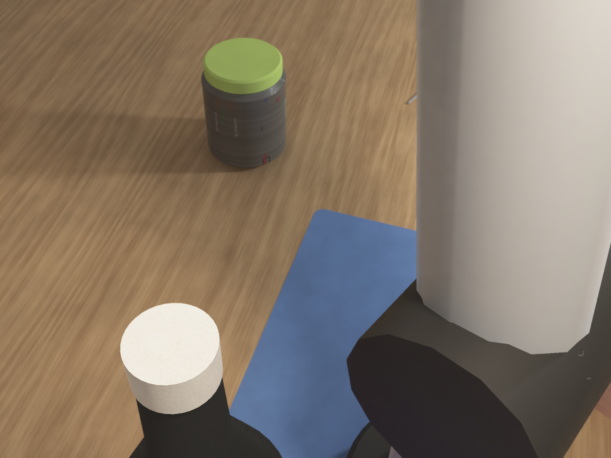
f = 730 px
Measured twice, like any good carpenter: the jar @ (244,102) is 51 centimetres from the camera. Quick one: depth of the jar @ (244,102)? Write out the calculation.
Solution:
Depth ≈ 51.0 cm (from the question)
There's nothing to calculate: the depth is 51.0 cm.
